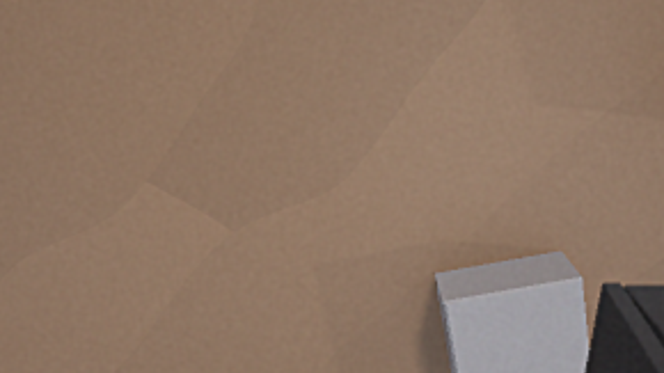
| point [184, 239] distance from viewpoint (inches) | 7 |
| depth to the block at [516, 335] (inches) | 7 |
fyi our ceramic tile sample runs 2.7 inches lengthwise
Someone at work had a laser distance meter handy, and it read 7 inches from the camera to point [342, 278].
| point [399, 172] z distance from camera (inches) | 7 |
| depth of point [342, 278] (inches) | 7 |
